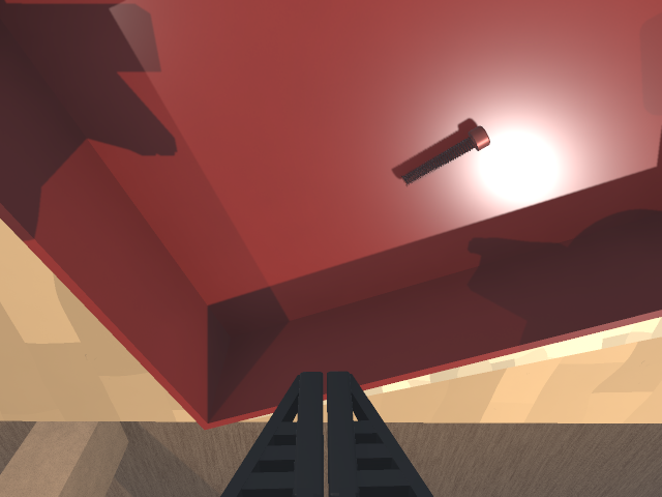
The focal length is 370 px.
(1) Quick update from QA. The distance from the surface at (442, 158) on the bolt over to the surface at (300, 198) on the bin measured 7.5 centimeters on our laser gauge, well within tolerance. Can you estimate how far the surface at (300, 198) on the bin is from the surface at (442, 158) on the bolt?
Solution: 7.5 centimeters
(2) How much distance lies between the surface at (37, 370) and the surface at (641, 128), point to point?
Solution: 40.9 centimeters
